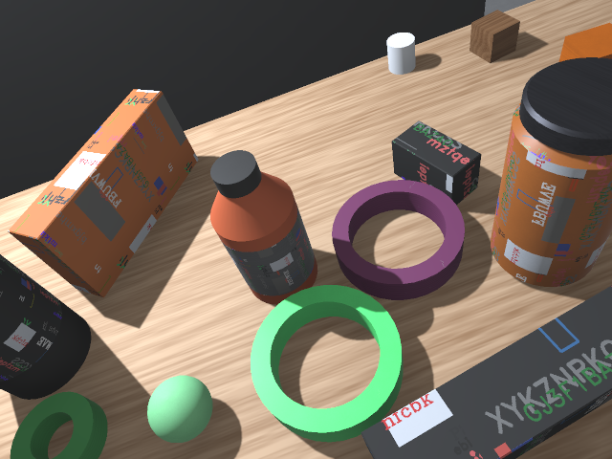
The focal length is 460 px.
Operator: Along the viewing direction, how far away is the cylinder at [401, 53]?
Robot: roughly 496 mm
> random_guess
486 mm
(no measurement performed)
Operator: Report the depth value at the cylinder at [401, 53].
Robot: roughly 496 mm
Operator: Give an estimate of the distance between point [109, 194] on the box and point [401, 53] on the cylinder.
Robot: roughly 333 mm
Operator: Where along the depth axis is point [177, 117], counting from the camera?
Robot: roughly 824 mm
